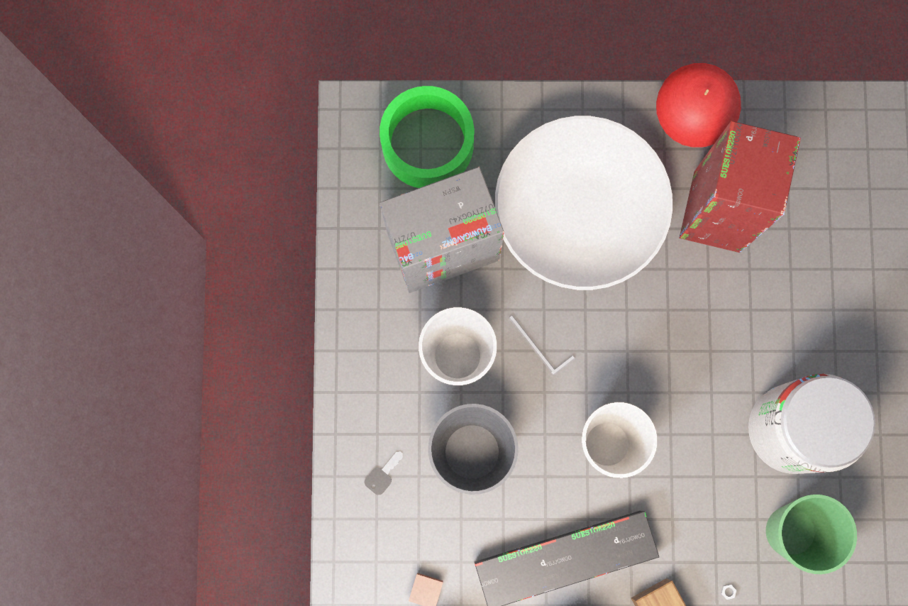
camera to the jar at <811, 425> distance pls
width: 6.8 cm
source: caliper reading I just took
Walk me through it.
True size = 6.8 cm (given)
Endpoints: (808, 375), (814, 472)
Size in pixels = √((814 - 808)² + (472 - 375)²) = 97 px
Focal length ≈ 1340 px
Distance from the camera = focal length × true size / size in pixels = 1340 × 6.8 / 97 = 93.9 cm
